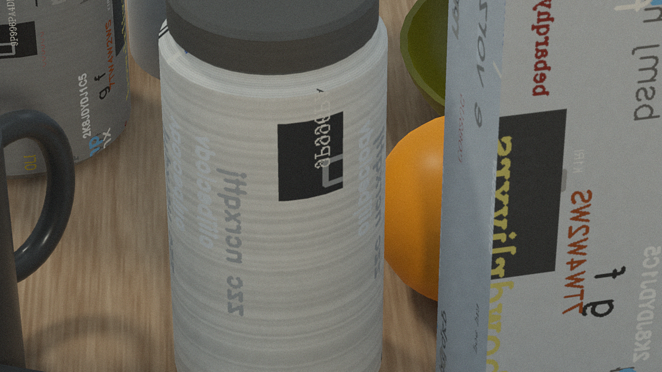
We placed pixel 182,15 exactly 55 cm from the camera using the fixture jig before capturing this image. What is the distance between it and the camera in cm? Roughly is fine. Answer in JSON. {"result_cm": 55}
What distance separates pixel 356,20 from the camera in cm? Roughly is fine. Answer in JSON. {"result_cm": 55}
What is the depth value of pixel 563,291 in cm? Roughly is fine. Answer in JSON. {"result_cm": 56}
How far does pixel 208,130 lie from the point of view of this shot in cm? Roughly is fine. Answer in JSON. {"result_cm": 56}
